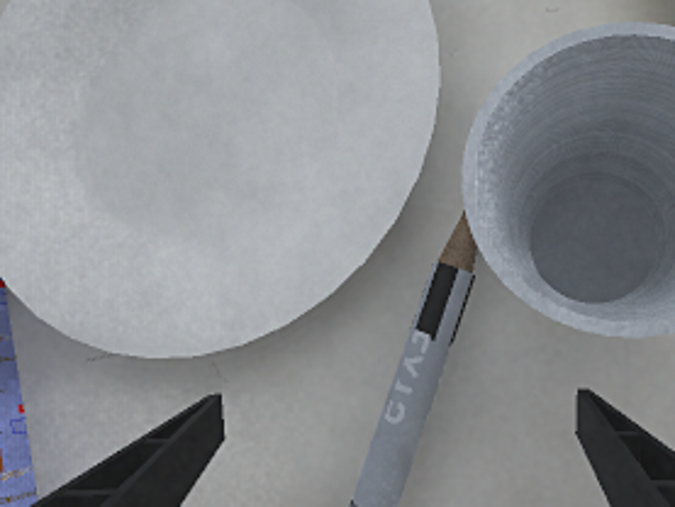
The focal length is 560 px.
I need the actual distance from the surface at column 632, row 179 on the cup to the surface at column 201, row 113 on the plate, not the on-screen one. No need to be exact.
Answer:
It's about 17 cm.
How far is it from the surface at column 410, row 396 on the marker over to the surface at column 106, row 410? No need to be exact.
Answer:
Approximately 12 cm.
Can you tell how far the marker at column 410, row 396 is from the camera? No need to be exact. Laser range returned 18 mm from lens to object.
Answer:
Roughly 18 cm. The 18 mm figure must have the wrong number or unit.
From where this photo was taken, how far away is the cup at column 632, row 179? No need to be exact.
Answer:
Close to 17 cm.
